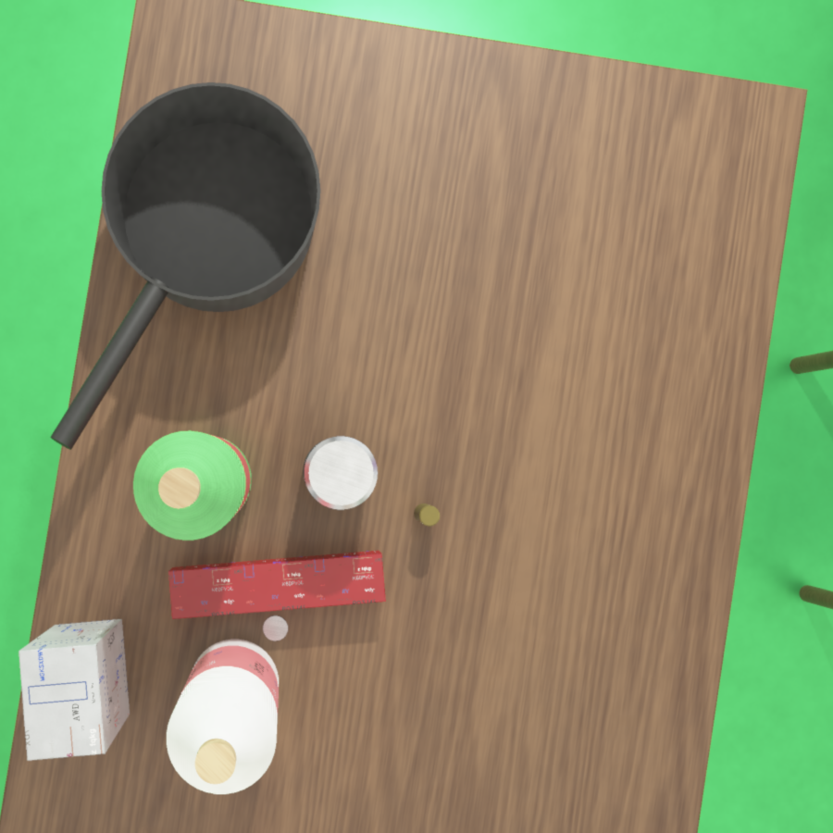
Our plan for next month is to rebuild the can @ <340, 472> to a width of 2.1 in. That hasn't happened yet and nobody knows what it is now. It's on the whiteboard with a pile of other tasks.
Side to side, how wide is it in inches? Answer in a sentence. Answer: The can @ <340, 472> measures 2.6 in across.
